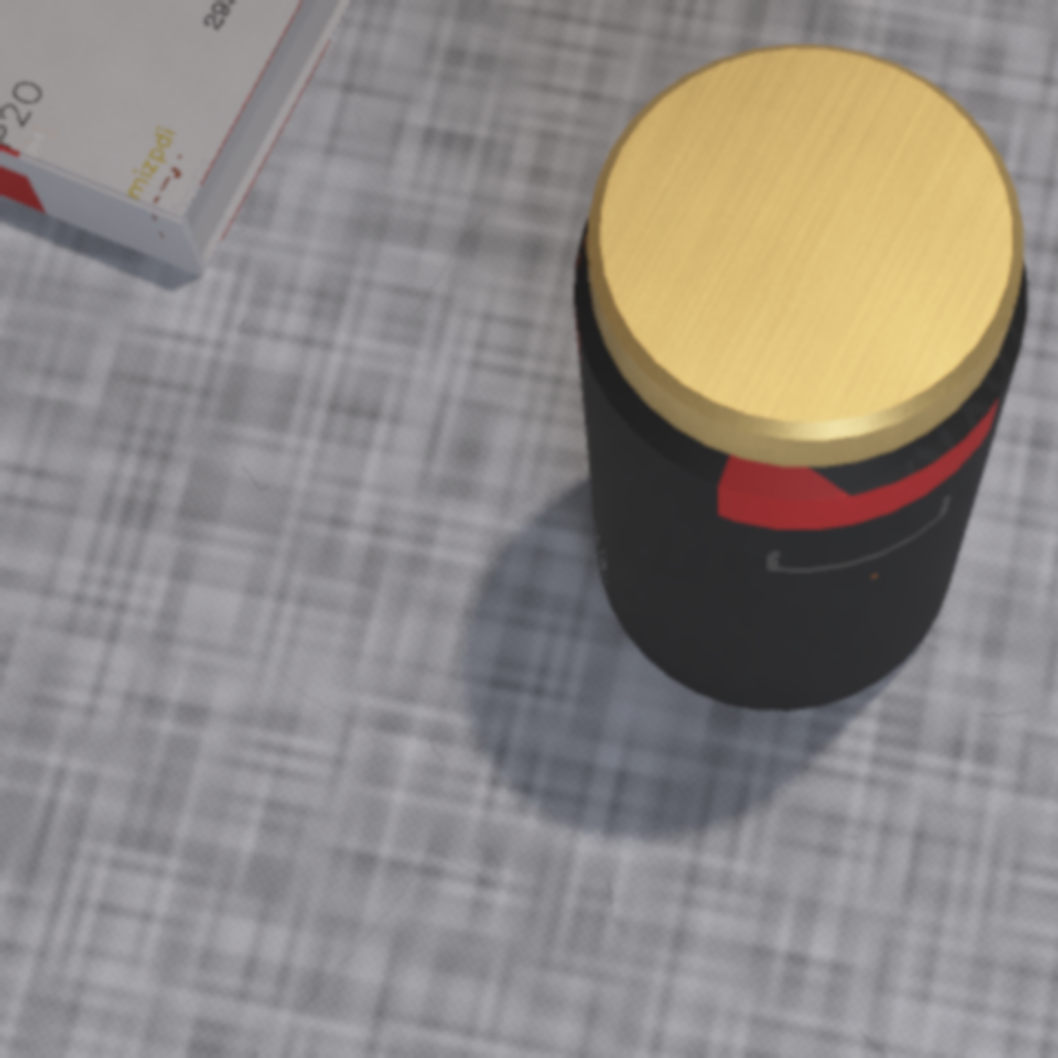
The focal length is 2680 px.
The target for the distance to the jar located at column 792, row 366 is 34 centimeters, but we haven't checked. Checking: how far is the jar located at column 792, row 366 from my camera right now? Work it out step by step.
Physical size ~ 6.8 cm
Edges: (583, 395), (1016, 358)
Size in the image = sqrt((1016 - 583)**2 + (395 - 358)**2) = 435 px
Depth = focal length * physical size / size in the image = 2680 * 6.8 / 435 = 41.9 cm
